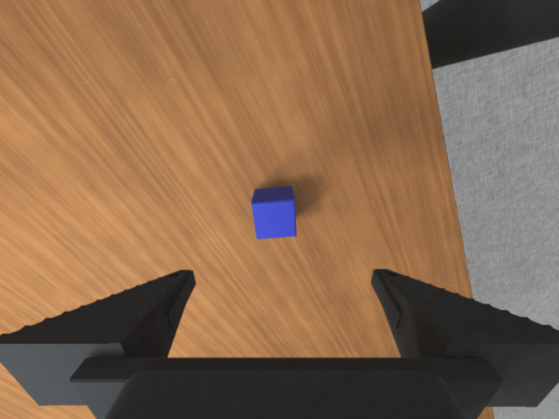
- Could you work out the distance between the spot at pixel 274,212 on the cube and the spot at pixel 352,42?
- About 14.3cm apart.
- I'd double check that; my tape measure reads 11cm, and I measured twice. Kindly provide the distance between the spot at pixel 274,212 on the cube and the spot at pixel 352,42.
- It's 11cm.
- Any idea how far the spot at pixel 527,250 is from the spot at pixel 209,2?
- 114.3cm
